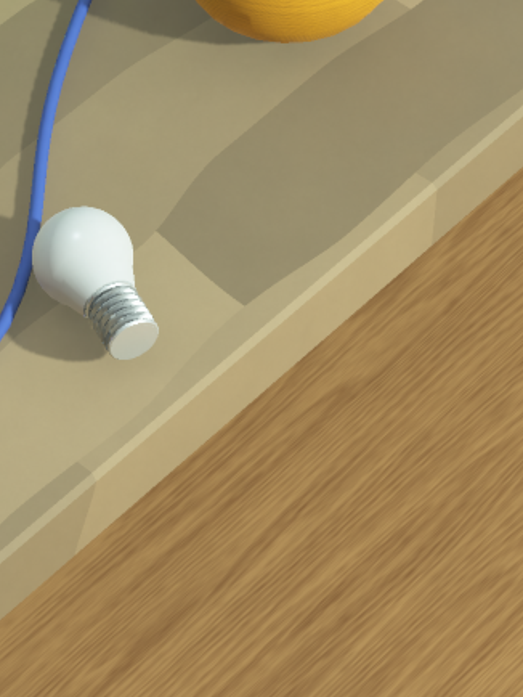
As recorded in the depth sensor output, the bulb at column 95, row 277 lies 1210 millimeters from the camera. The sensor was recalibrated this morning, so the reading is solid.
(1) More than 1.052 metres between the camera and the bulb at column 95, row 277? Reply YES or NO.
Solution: YES
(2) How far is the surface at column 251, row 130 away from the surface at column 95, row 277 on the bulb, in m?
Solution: 0.122 metres
